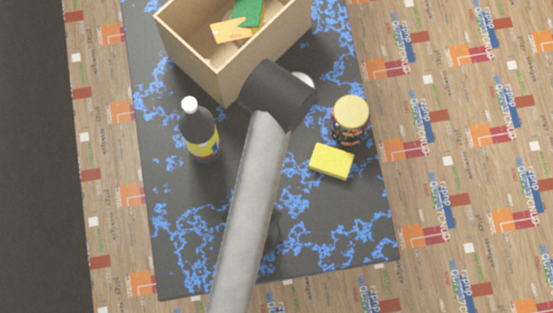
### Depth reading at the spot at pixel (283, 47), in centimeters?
About 194 cm.

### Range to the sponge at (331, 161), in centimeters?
About 186 cm.

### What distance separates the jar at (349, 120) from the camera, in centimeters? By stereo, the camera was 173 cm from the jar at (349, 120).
173 cm.

